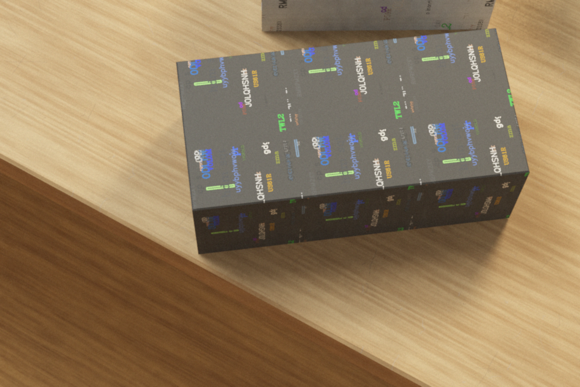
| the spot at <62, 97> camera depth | 74.9 cm |
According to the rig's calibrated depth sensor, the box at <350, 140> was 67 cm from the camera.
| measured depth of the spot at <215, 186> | 65.7 cm |
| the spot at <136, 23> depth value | 77.4 cm |
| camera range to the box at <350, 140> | 67 cm |
